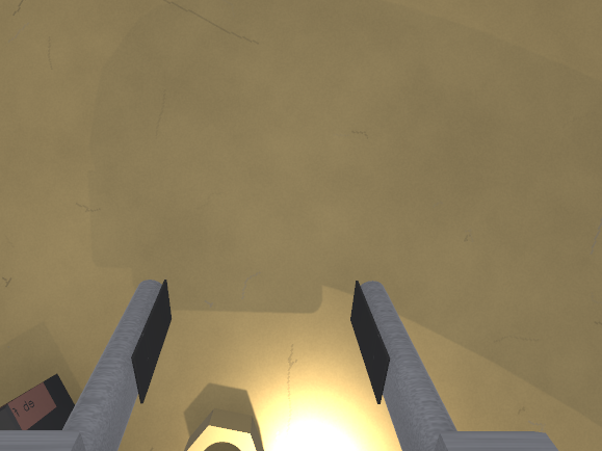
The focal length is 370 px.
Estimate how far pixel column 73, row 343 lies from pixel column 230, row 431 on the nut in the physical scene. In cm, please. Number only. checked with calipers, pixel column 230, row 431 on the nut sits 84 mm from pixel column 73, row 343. 8.4
